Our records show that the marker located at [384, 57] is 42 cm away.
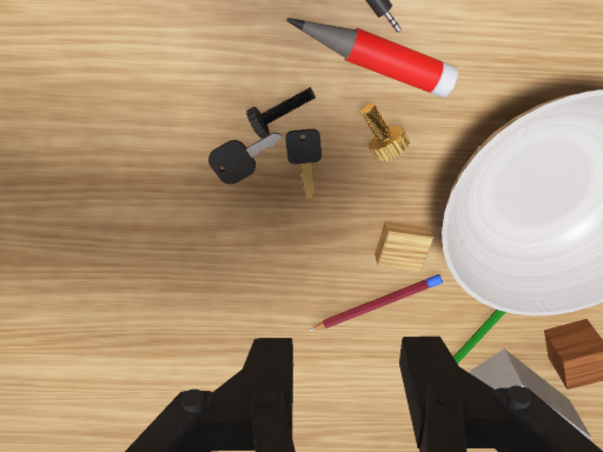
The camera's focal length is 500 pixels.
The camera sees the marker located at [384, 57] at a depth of 42 cm.
